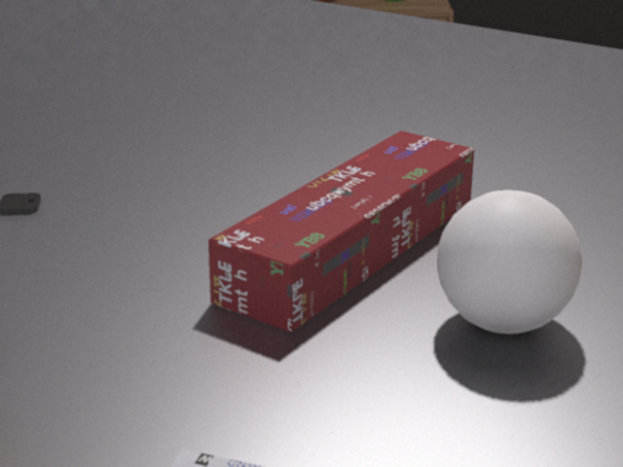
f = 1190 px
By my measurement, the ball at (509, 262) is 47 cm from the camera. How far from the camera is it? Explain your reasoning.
Depth ≈ 47.0 cm (from the question)
No estimate is needed, so the answer is 47.0 cm.
